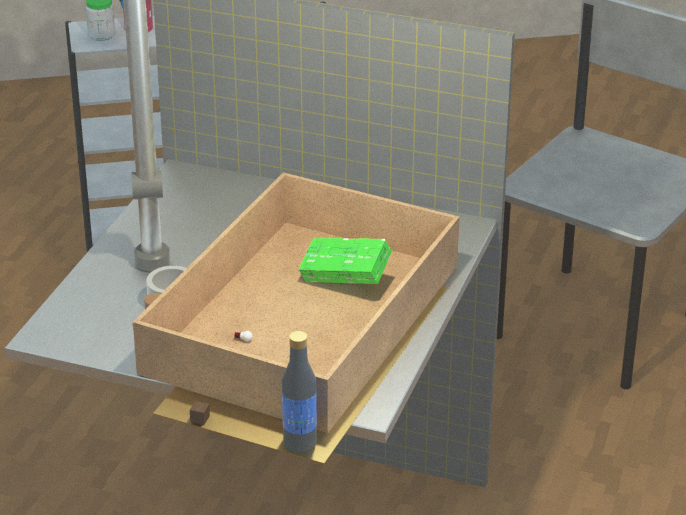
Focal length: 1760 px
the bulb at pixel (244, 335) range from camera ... 11.1 ft
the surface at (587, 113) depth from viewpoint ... 18.7 ft
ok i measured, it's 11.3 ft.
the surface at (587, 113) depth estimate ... 11.3 ft
